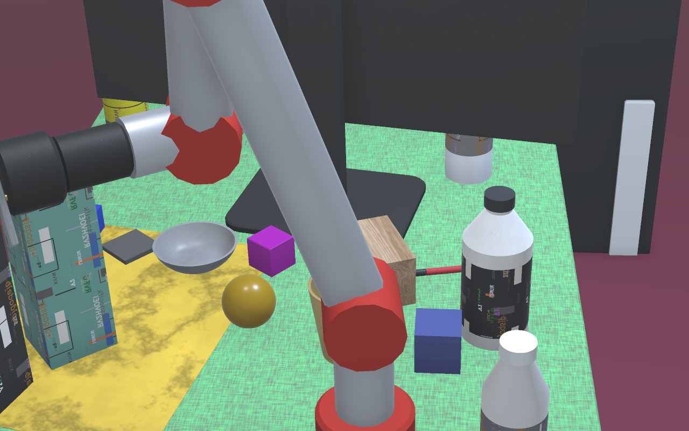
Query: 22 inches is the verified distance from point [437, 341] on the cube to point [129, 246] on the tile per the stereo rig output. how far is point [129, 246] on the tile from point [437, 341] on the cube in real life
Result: 22 inches
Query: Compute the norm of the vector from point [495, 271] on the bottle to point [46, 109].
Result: About 138.5 inches
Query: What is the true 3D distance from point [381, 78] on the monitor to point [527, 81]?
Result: About 8.7 inches
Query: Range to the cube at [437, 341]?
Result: About 58.7 inches
